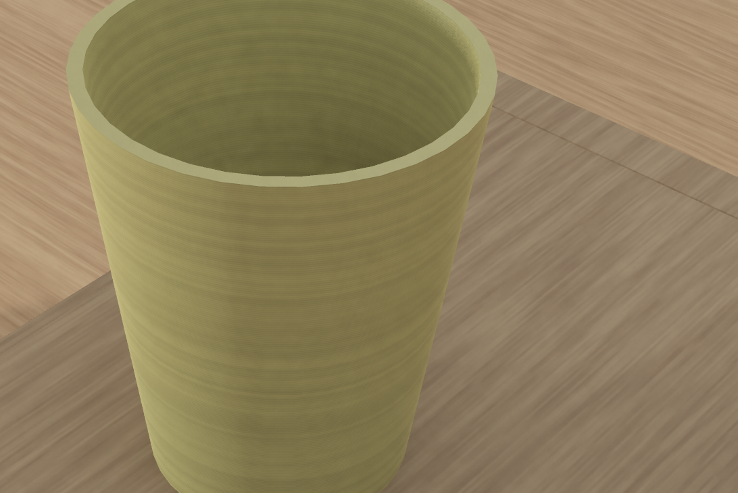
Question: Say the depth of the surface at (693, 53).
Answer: ~152.6 cm.

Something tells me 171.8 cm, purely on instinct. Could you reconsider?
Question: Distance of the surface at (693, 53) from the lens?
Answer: ~152.6 cm.

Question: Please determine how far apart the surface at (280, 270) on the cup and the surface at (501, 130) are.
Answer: ~18.3 cm.

